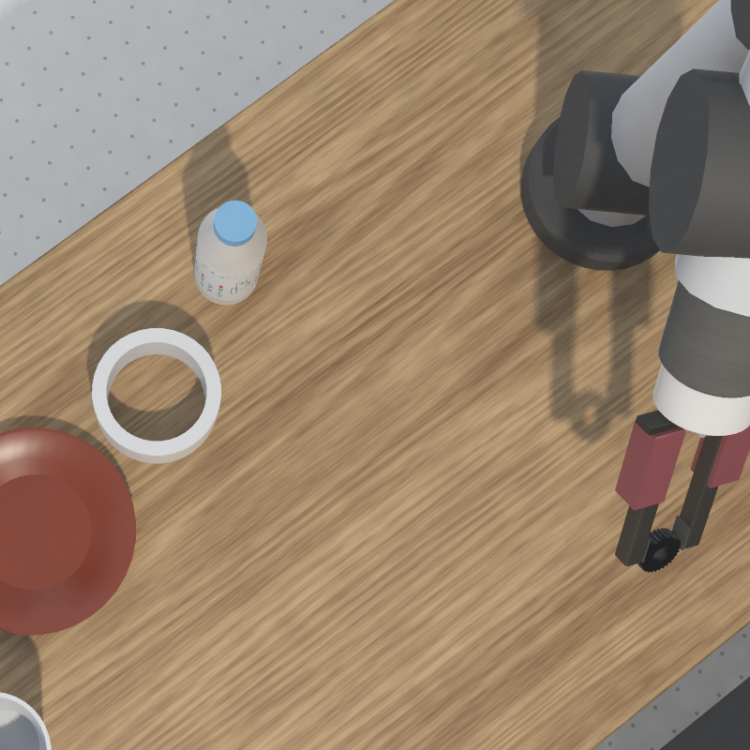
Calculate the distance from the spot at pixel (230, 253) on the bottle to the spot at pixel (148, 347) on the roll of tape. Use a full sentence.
The spot at pixel (230, 253) on the bottle and the spot at pixel (148, 347) on the roll of tape are 0.122 metres apart.
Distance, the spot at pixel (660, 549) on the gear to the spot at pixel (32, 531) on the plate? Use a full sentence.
As the crow flies, the spot at pixel (660, 549) on the gear to the spot at pixel (32, 531) on the plate is 0.462 metres.
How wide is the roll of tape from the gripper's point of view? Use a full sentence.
In reality, the roll of tape is 0.097 metres wide.
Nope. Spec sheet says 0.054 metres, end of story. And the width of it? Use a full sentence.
Edge to edge, the roll of tape spans 0.054 metres.
